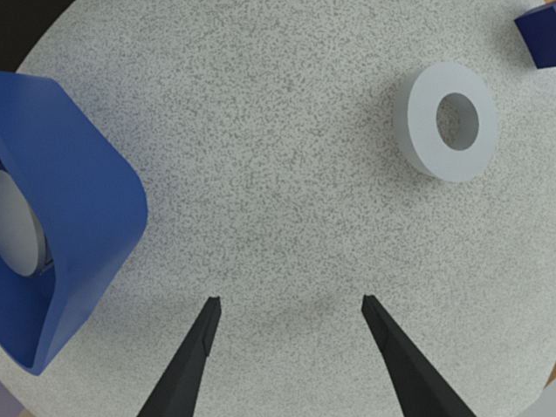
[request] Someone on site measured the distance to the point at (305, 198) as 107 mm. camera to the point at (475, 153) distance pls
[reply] 86 mm
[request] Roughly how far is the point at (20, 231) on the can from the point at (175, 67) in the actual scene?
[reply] 109 mm
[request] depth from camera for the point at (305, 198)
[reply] 107 mm
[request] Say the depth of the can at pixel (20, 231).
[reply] 83 mm
